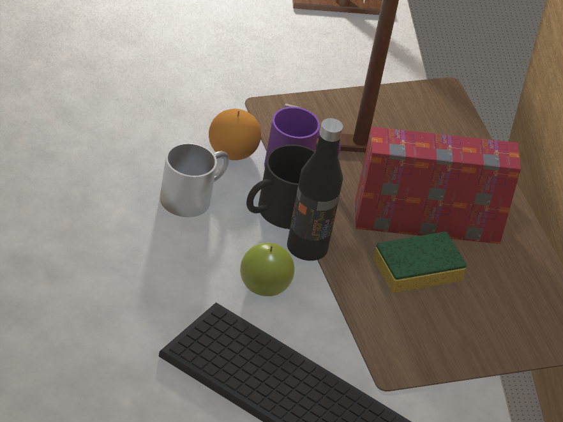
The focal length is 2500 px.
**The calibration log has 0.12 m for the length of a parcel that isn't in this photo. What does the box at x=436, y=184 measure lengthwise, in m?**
0.22

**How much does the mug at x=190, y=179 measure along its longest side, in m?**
0.11

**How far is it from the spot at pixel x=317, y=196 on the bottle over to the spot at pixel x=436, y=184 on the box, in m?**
0.19

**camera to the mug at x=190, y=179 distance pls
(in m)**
3.56

